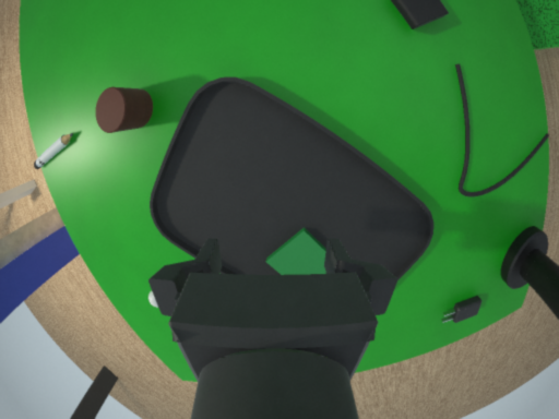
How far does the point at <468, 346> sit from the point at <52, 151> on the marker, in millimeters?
2256 millimeters
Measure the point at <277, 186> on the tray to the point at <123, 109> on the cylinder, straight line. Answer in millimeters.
146 millimeters
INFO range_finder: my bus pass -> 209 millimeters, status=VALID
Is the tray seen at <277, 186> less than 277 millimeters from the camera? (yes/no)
yes
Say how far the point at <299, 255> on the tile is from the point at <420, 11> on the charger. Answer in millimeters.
245 millimeters
